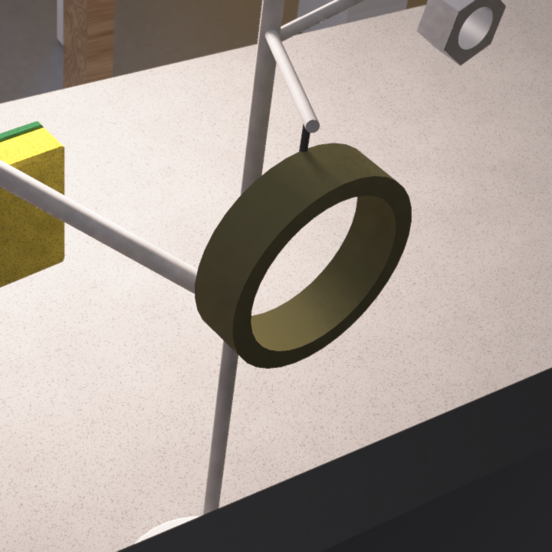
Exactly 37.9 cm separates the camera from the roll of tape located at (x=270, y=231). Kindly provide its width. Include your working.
Distance from the camera = 37.9 cm (from the question)
Edges: (220, 337), (383, 170)
Span in pixels = sqrt((383 - 220)**2 + (337 - 170)**2) = 233 px
Focal length ~ 1340 px
True span = distance from the camera * span in pixels / focal length = 37.9 * 233 / 1340 = 6.6 cm
